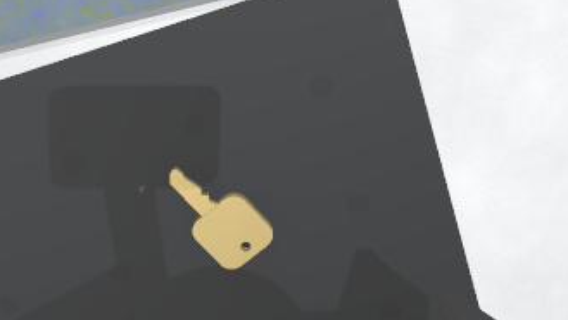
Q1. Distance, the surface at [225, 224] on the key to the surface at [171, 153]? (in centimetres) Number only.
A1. 3

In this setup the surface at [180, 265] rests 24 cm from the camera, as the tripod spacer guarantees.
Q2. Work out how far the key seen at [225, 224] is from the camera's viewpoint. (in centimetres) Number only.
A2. 23

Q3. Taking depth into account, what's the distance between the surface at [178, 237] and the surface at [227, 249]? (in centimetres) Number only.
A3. 2

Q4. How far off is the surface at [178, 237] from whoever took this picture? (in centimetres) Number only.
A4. 24

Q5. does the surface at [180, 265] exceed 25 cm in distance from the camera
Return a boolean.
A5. False

